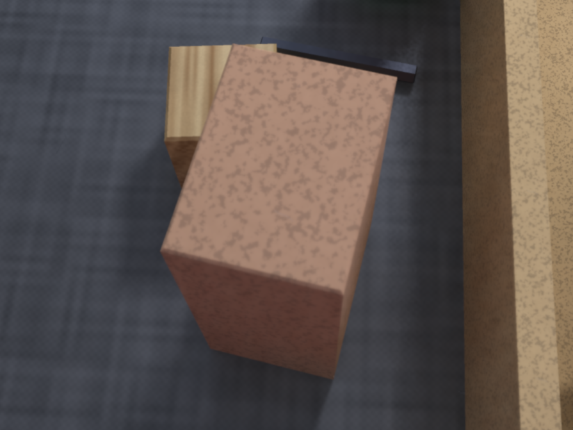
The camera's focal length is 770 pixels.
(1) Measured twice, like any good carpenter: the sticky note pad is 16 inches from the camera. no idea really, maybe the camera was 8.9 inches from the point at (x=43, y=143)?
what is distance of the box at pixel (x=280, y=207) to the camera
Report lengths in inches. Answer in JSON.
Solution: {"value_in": 7.5}
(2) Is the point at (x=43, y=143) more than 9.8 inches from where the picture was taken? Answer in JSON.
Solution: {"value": true}
